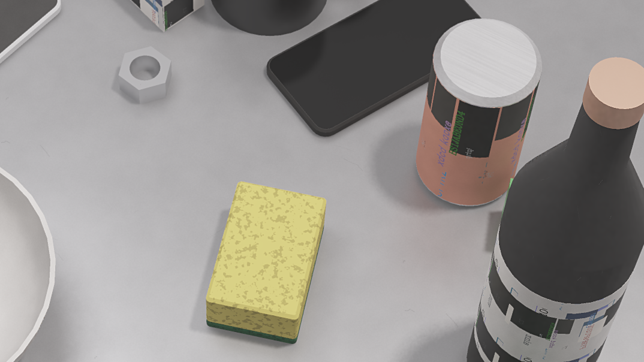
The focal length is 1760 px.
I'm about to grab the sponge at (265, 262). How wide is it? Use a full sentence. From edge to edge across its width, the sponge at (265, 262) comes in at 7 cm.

The true width of the sponge at (265, 262) is 7 cm.

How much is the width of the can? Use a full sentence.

Width-wise, the can comes in at 7.6 cm.

